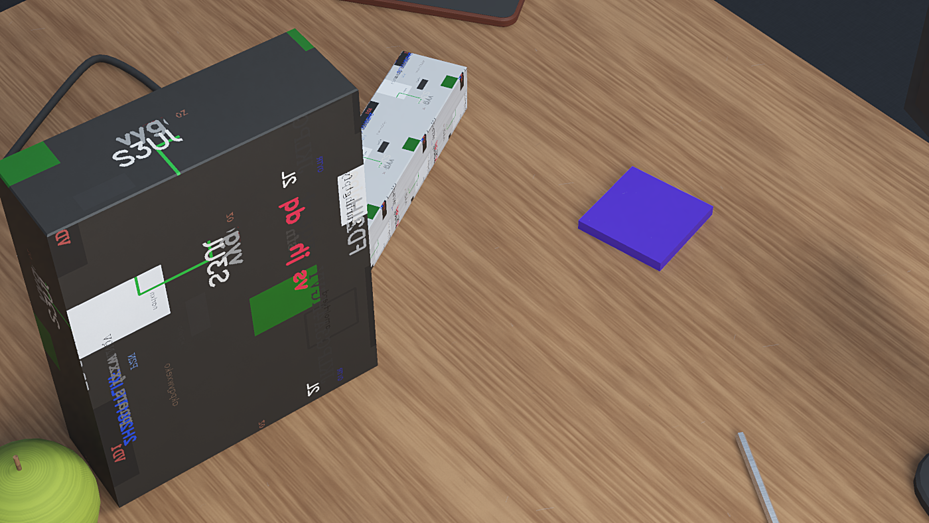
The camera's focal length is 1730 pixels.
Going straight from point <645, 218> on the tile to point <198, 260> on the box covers 32.9 cm.
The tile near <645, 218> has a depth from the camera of 106.9 cm.
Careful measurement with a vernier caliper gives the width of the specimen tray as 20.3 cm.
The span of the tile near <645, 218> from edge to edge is 6.2 cm.
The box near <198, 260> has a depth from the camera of 84.9 cm.
